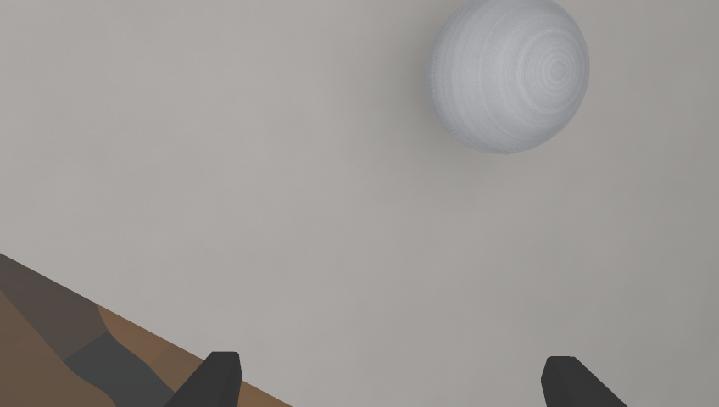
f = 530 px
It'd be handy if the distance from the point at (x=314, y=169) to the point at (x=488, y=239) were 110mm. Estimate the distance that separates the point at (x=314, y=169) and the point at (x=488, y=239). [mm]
87mm
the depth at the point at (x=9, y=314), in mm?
174mm
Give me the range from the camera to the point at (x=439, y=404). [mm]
242mm
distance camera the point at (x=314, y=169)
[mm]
201mm
